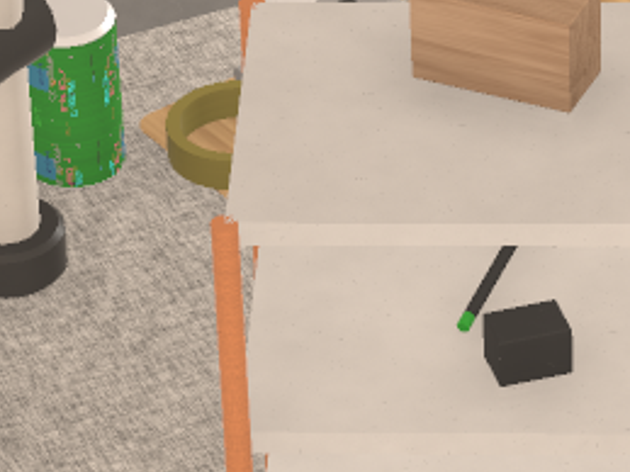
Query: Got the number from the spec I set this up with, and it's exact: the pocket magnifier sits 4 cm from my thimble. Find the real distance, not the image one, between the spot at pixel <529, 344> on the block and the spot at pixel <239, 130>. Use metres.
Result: 0.2 m.
